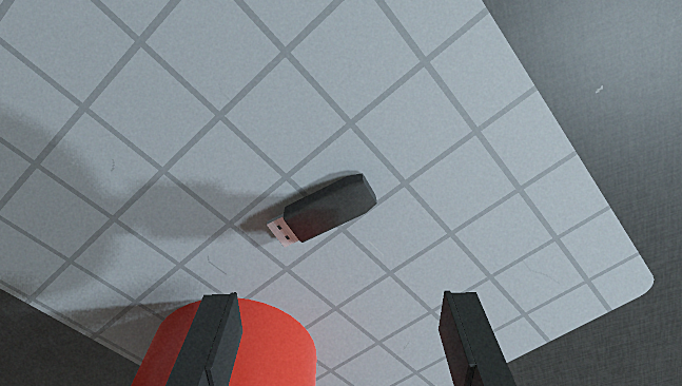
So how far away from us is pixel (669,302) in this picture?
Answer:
21.1 cm
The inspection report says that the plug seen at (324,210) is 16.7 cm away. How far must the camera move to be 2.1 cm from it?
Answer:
14.6 cm
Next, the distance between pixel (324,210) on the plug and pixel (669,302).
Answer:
19.2 cm
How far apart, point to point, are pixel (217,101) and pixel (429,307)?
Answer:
14.3 cm
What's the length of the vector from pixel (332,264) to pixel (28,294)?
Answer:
15 cm
